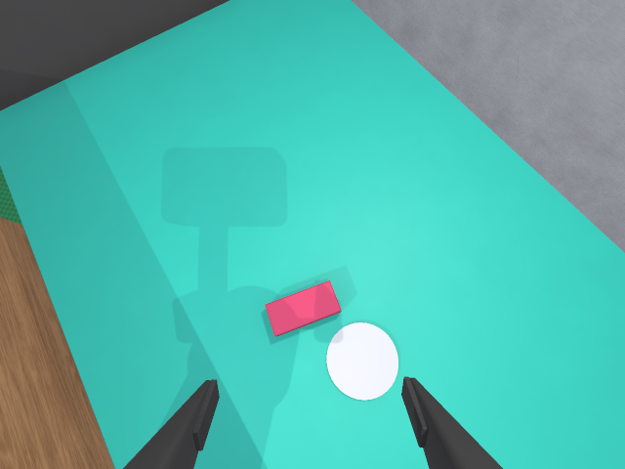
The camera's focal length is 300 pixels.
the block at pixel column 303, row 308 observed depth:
38.7 centimeters
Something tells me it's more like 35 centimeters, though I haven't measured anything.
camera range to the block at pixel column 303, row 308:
38.7 centimeters
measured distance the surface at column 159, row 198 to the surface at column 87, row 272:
14.6 centimeters
